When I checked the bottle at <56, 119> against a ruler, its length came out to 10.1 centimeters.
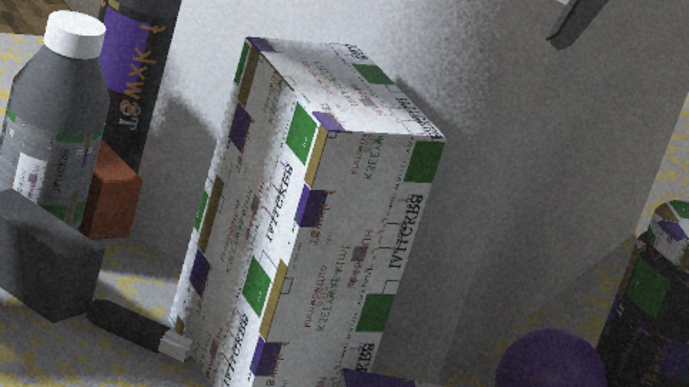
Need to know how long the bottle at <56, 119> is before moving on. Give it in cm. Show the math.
Real span = 10.1 cm (given)
There's nothing to calculate: the length is 10.1 cm.
